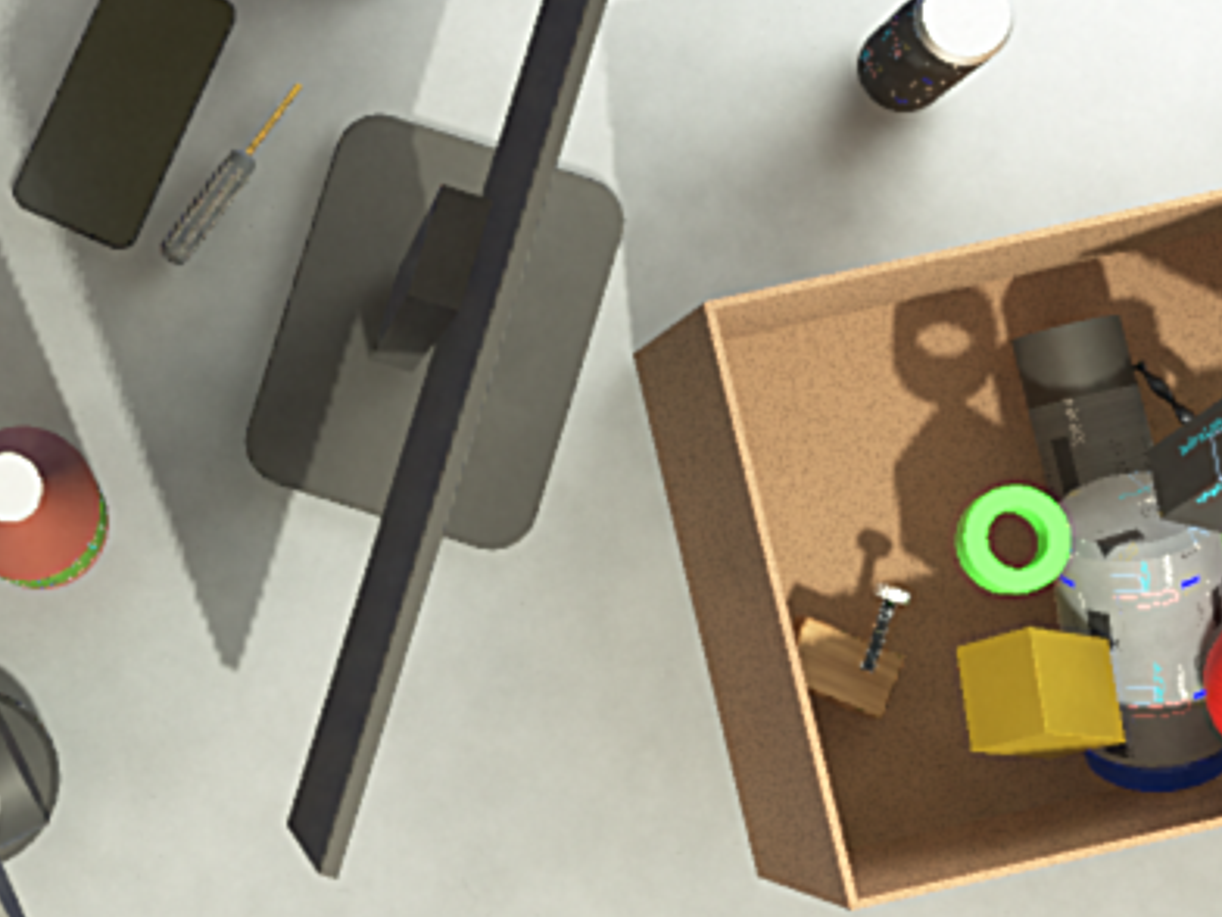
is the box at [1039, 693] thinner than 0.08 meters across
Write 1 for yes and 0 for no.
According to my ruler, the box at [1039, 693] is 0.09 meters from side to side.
0
